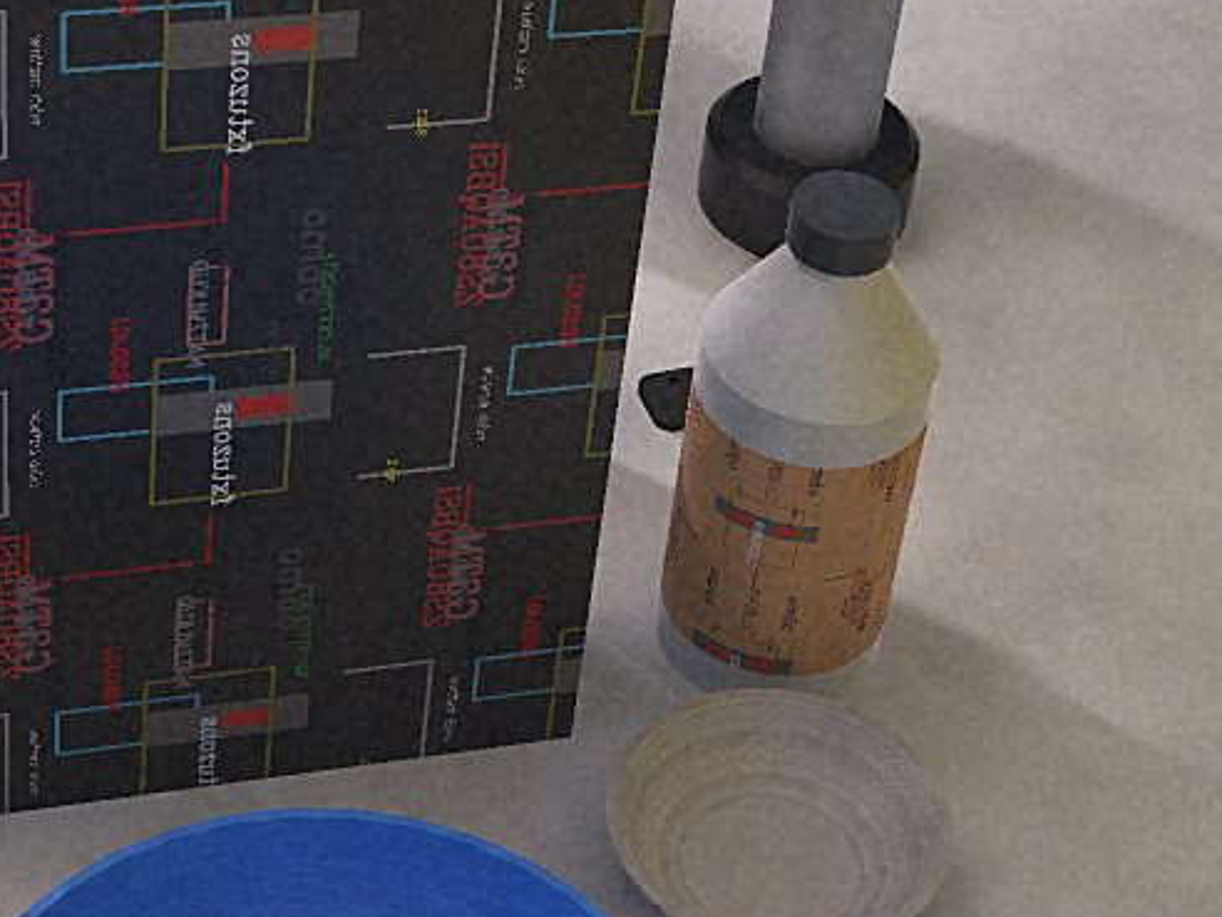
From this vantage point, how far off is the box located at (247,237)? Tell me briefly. Looks like 88.2 centimetres.
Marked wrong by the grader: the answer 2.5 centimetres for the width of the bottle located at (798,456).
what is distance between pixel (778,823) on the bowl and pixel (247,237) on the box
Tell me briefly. About 25.1 centimetres, straight-line.
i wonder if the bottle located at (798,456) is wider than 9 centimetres no
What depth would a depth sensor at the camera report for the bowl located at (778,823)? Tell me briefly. Depth: 102.3 centimetres.
